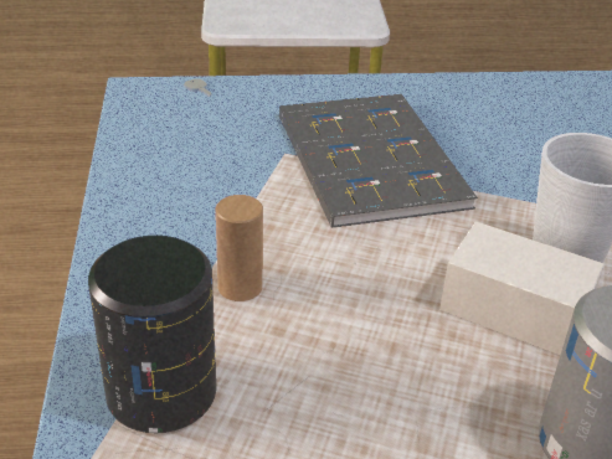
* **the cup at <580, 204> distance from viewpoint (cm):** 61
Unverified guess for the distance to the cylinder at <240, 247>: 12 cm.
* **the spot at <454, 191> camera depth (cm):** 76
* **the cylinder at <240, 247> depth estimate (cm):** 62
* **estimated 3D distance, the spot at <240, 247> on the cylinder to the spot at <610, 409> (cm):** 27
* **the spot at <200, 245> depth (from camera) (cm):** 70
